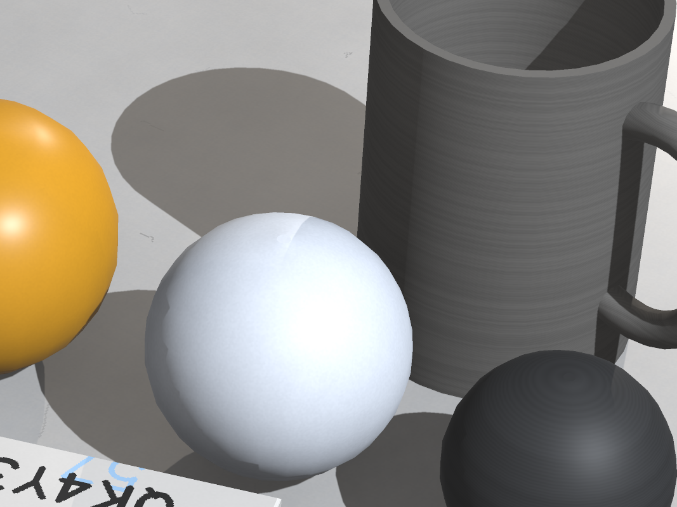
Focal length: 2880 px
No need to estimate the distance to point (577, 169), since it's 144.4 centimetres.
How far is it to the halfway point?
72.2 centimetres
